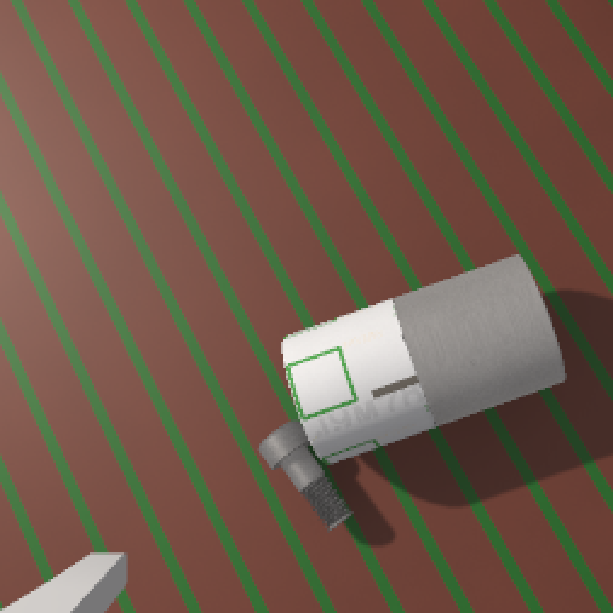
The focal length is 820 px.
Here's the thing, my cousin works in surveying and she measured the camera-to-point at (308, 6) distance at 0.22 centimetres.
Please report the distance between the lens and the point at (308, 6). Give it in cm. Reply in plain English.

Roughly 24.2 centimetres. The 0.22 centimetres figure must have the wrong number or unit.

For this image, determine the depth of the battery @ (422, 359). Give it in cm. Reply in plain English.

Approximately 18.4 centimetres.

